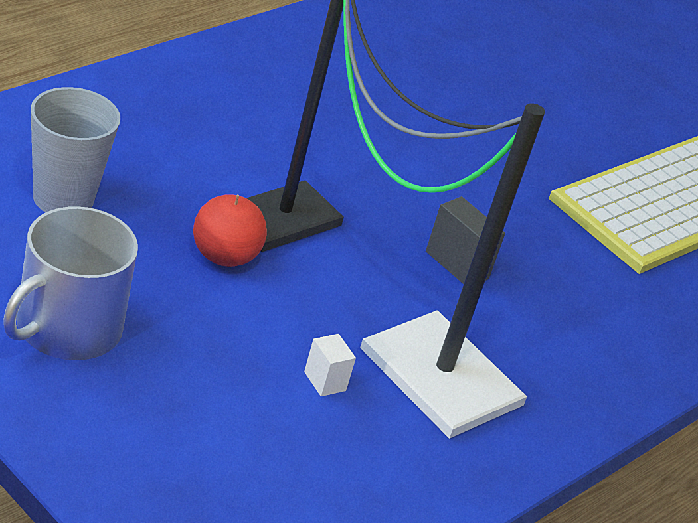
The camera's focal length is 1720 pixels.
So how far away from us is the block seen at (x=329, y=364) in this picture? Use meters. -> 1.45 metres
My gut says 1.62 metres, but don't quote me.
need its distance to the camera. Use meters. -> 1.45 metres
